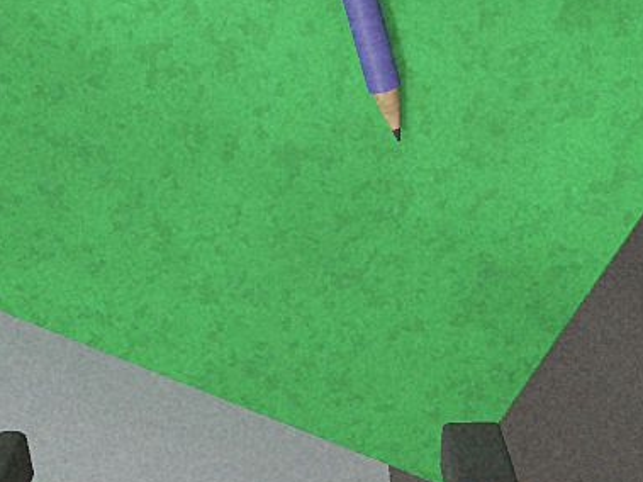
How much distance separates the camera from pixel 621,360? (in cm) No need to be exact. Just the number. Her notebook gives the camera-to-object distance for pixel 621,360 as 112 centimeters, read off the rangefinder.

112

